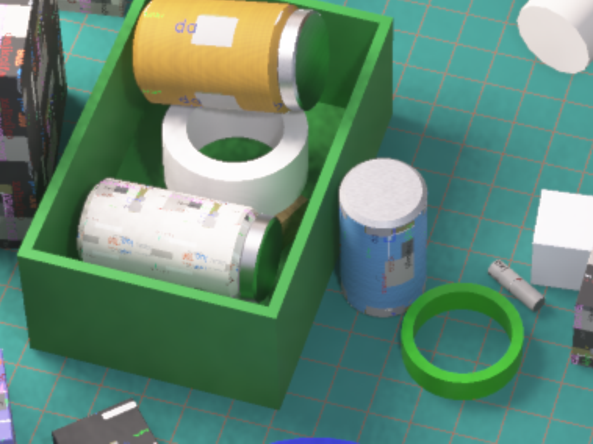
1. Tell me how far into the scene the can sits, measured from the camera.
approximately 248cm
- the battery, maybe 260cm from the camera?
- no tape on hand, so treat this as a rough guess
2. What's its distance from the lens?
approximately 257cm
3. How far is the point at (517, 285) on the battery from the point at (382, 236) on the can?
approximately 14cm
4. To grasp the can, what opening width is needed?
approximately 6cm
